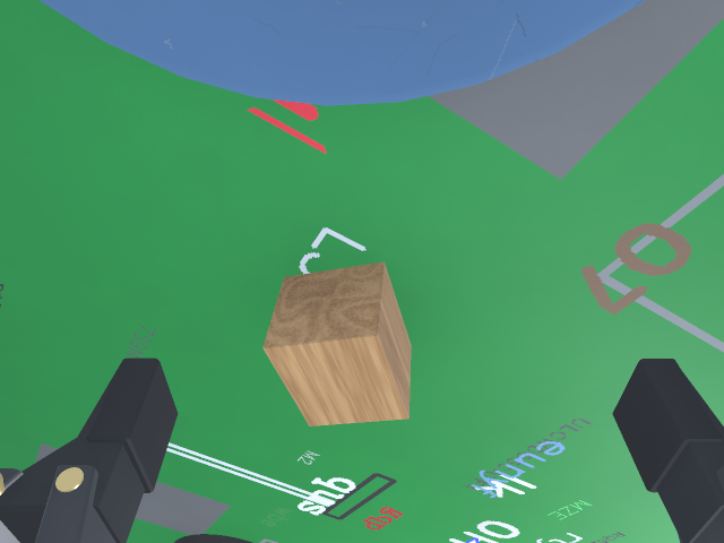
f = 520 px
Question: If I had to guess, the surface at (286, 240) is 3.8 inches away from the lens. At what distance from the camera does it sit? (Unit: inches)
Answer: Approx. 7.8 inches

